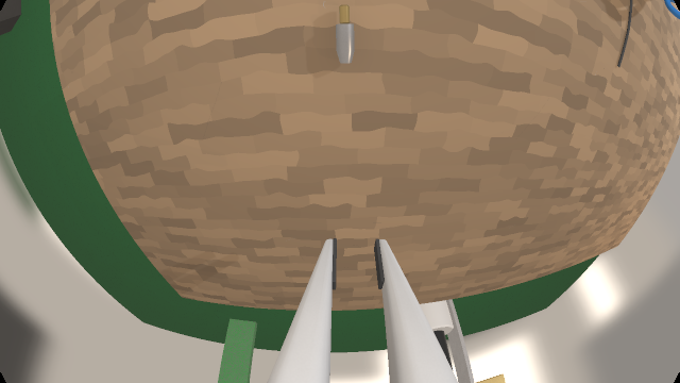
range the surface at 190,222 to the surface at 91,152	0.135 m
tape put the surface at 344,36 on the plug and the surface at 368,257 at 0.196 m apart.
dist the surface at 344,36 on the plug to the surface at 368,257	0.196 m
